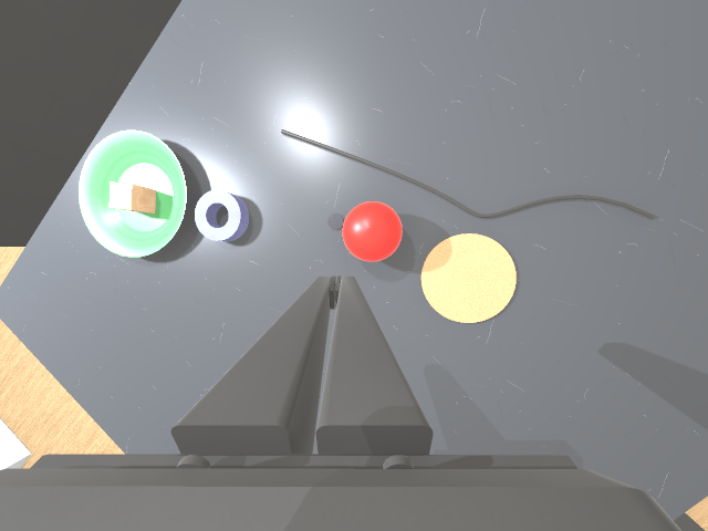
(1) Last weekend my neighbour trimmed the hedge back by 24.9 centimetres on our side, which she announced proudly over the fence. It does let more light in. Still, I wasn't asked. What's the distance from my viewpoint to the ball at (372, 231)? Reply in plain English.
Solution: The depth is 24.2 centimetres.
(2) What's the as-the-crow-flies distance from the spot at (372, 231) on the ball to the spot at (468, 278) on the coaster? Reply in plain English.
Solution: Just about 13.4 centimetres.
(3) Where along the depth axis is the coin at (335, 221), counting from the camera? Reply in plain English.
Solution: 31.1 centimetres, roughly.
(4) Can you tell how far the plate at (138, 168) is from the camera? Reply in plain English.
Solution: I'd estimate 34.6 centimetres.
